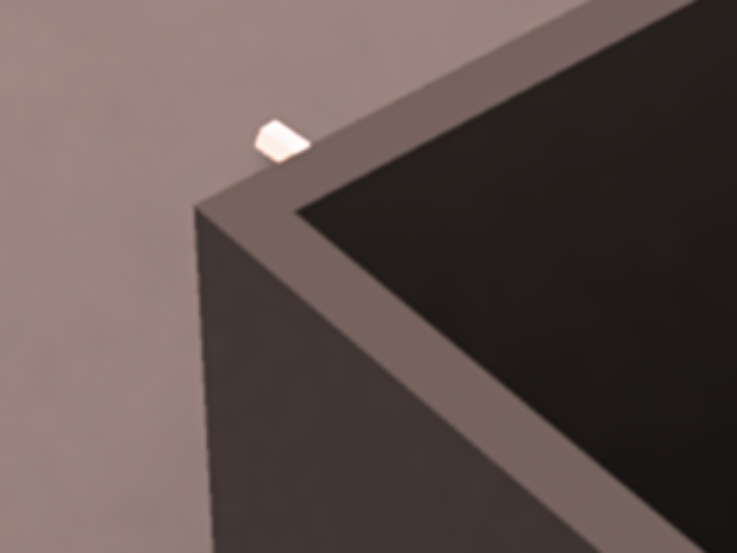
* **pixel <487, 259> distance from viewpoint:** 32.1 cm
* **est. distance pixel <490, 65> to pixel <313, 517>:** 4.1 cm
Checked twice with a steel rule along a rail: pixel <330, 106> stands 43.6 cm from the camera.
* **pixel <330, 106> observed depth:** 43.6 cm
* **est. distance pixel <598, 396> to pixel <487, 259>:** 2.8 cm
